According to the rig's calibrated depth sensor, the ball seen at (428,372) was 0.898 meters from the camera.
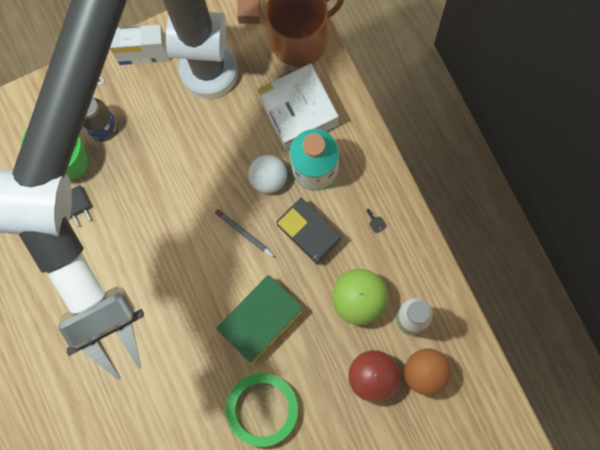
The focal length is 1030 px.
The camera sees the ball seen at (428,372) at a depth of 0.898 meters.
